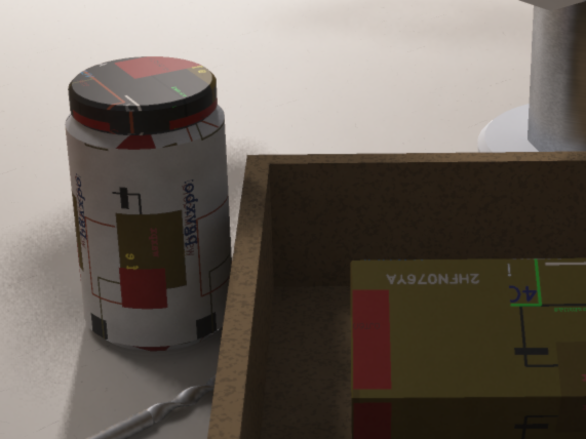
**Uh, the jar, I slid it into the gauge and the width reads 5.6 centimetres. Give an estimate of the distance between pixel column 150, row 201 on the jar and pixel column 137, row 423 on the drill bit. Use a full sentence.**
The vector from pixel column 150, row 201 on the jar to pixel column 137, row 423 on the drill bit has a length of 7.9 centimetres.

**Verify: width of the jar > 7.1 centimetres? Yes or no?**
no

